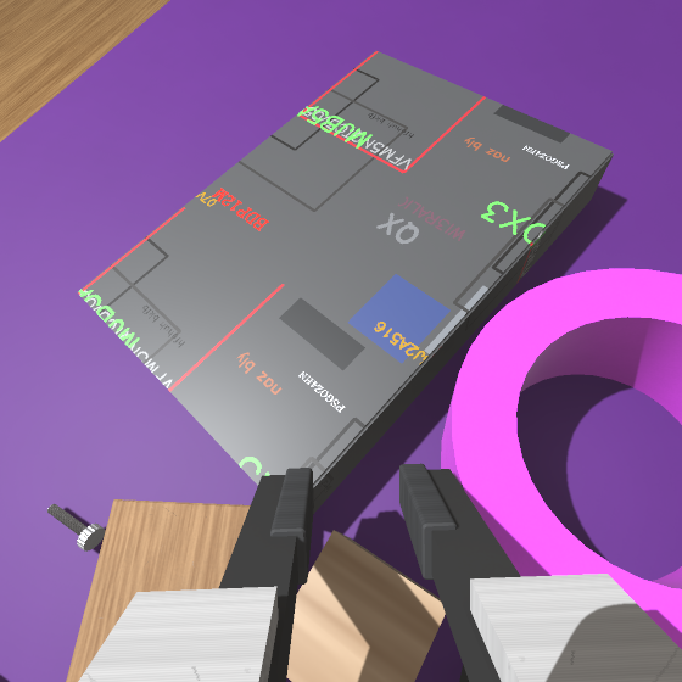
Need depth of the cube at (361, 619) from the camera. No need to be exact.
0.12 m from the camera.
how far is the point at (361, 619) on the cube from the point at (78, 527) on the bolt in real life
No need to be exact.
About 0.12 m.
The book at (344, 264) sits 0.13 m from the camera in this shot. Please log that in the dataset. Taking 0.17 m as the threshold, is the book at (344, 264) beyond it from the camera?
no
